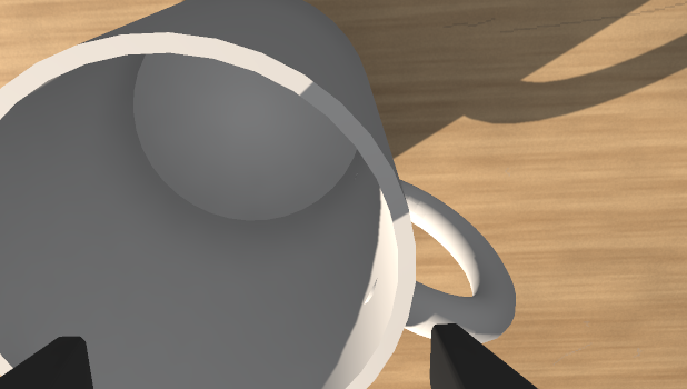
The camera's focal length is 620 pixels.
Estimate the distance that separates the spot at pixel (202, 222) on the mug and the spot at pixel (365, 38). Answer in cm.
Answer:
approx. 7.9 centimeters
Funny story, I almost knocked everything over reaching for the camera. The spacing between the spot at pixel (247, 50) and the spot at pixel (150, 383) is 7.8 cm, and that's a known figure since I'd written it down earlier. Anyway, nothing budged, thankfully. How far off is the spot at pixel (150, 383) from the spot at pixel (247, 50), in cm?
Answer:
7.8 centimeters
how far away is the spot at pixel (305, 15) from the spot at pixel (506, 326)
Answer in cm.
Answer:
approx. 9 centimeters
